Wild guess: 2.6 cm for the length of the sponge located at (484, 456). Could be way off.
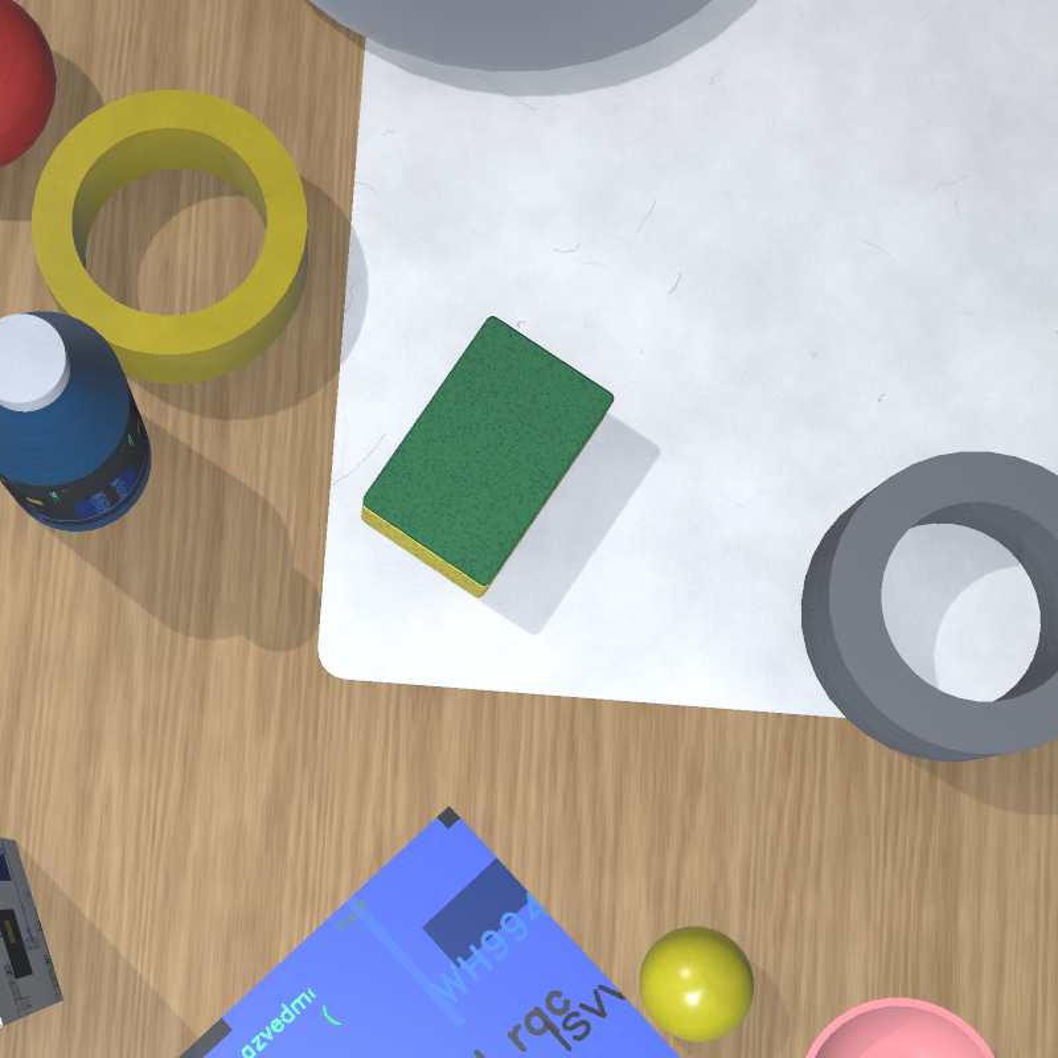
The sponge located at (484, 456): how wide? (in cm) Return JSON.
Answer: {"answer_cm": 5.8}
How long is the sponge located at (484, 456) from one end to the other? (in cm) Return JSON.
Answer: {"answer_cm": 9.4}
